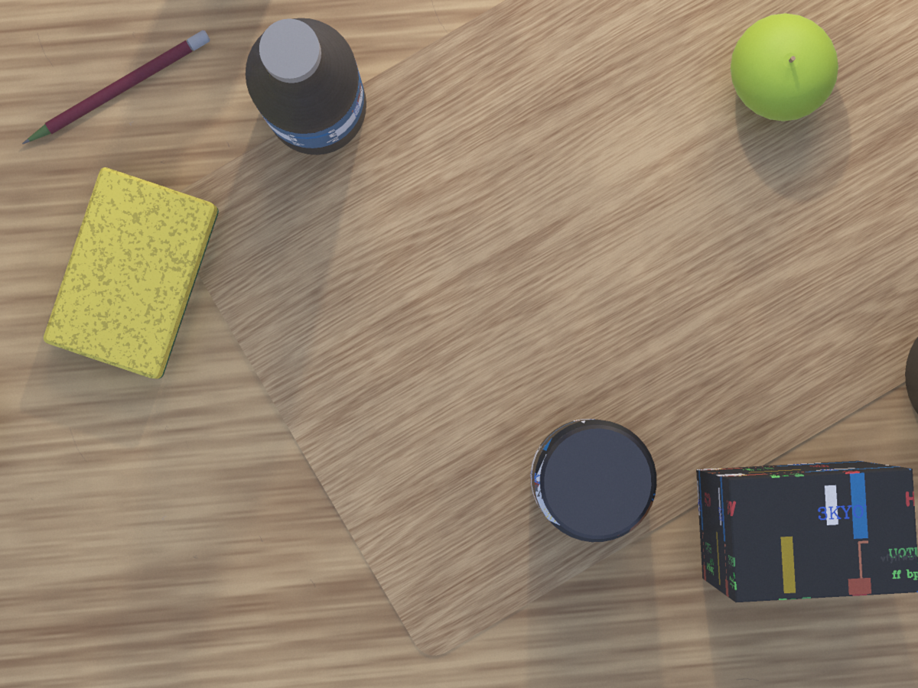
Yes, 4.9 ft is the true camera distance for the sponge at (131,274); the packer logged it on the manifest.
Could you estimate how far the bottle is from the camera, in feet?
Approx. 4.3 ft
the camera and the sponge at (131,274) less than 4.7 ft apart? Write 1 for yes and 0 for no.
0
